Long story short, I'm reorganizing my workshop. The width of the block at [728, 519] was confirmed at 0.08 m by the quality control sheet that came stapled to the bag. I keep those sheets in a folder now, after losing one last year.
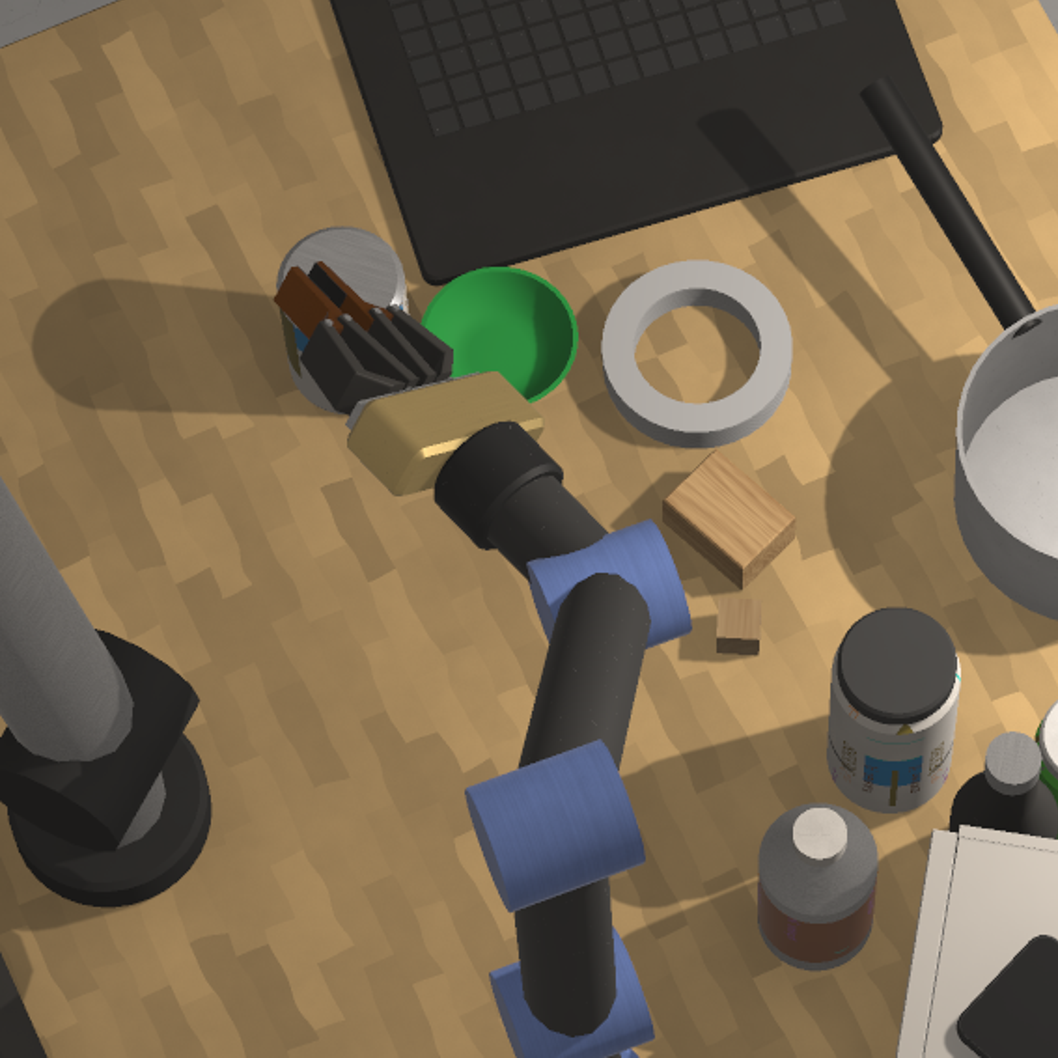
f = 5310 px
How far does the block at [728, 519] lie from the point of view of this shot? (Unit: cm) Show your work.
Real span = 8.0 cm (given)
Edge pixels: (683, 480), (774, 558)
Span in the image = √((774 − 683)² + (558 − 480)²) = 120 px
Distance = focal length × real span ÷ span in the image = 5310 × 8.0 ÷ 120 = 354.0 cm
